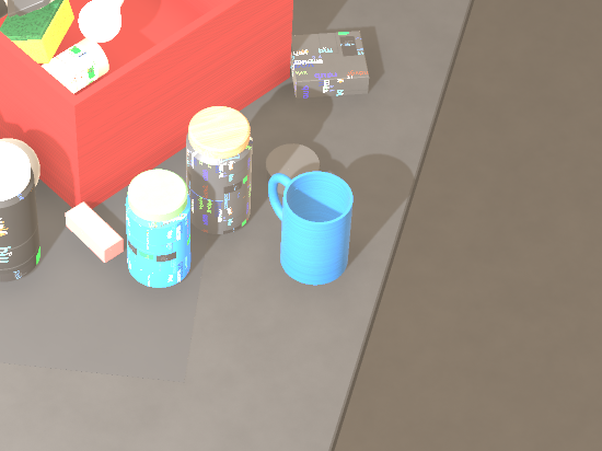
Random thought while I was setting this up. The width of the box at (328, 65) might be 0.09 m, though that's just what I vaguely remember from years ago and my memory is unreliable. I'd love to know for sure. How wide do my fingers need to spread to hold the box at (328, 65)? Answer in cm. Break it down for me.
Distance from the camera ≈ 234.4 cm
Opposite edges: (290, 67), (365, 62)
Span in pixels = √((365 − 290)² + (67 − 62)²) = 75 px
Focal length ≈ 2140 px
True span = distance from the camera × span in pixels ÷ focal length = 234.4 × 75 ÷ 2140 = 8.2 cm
